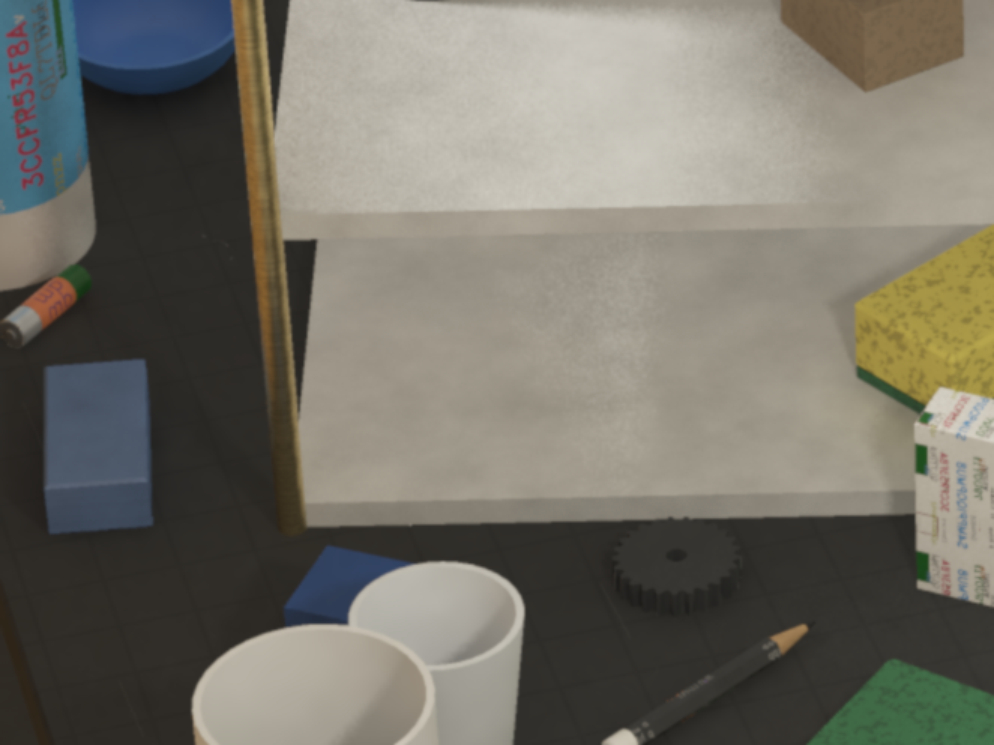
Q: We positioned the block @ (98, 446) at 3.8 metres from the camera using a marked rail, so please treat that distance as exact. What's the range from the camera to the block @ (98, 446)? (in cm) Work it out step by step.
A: Distance ~ 380.0 cm (as stated)
So the depth is 380.0 cm.
